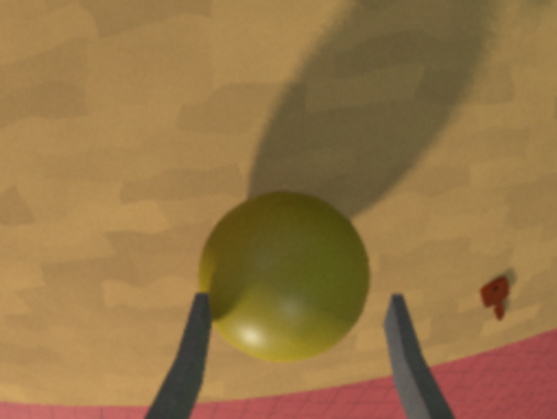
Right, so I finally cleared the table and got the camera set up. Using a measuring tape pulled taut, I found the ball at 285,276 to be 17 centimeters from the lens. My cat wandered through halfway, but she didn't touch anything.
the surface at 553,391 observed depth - 42.5 centimeters.
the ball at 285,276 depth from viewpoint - 17 centimeters.
